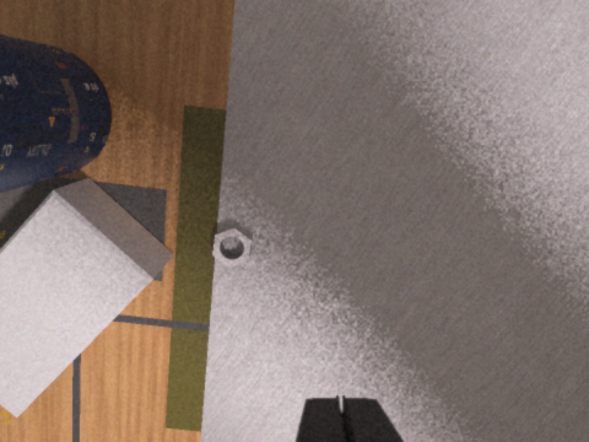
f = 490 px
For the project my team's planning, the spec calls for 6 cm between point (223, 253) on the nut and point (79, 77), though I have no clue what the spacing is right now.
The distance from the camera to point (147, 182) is 22 cm.
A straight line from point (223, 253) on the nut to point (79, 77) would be 9 cm long.
